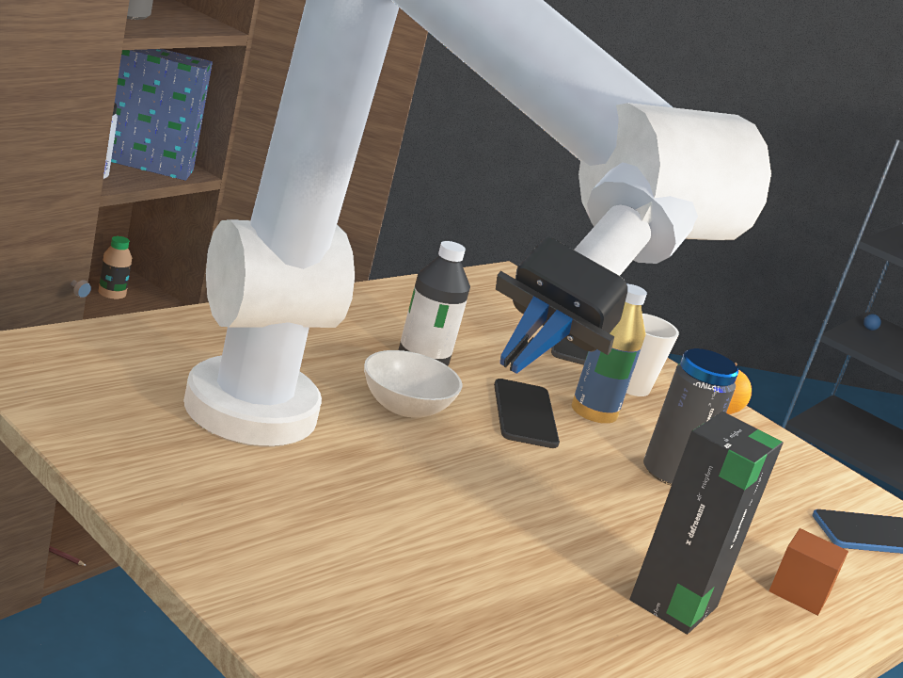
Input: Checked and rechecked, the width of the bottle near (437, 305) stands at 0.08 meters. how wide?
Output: 0.08 meters
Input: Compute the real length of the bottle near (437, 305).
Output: around 0.18 meters
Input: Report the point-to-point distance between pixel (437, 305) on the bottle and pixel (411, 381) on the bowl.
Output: around 0.13 meters
